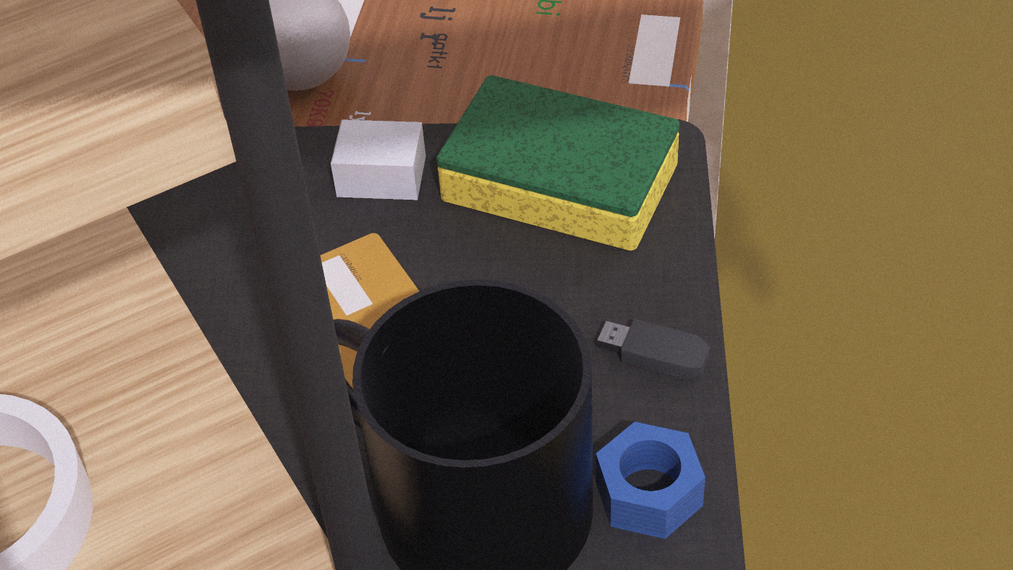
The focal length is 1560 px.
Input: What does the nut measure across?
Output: roughly 0.043 meters
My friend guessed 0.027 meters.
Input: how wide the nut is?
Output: roughly 0.043 meters
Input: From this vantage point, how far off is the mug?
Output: roughly 0.646 meters
